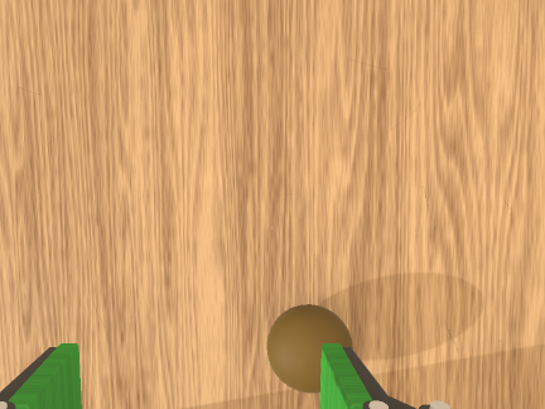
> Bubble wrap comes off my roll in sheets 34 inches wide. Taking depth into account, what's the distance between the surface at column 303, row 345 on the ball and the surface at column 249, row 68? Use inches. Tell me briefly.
~5.4 inches
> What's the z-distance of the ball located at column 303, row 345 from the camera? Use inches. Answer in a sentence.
That's 7.4 inches.
